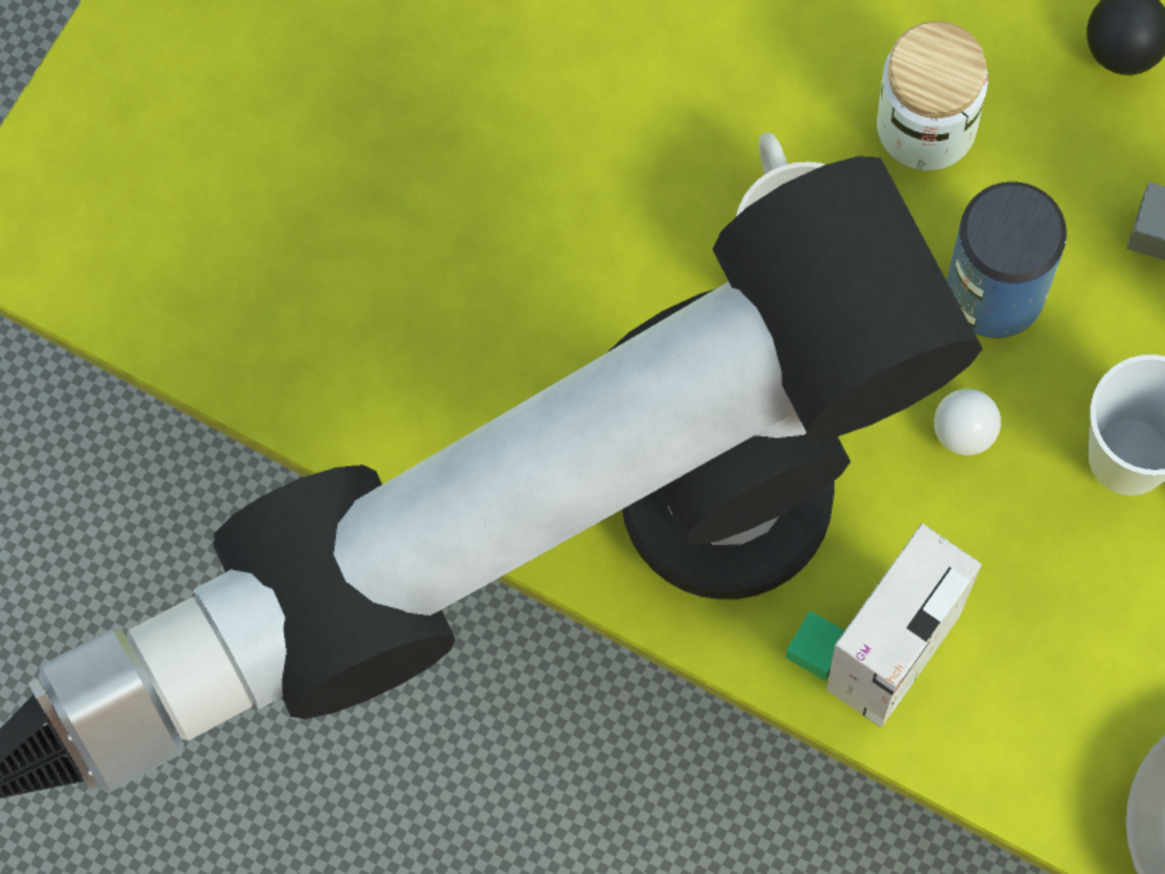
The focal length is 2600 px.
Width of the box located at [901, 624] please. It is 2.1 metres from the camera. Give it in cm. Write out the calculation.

Depth: about 210.0 cm (given)
Opposite edges: (867, 601), (935, 649)
Size in pixels = sqrt((935 - 867)^2 + (649 - 601)^2) = 83 px
Actual size = depth * size in pixels / focal length = 210.0 * 83 / 2600 = 6.7 cm
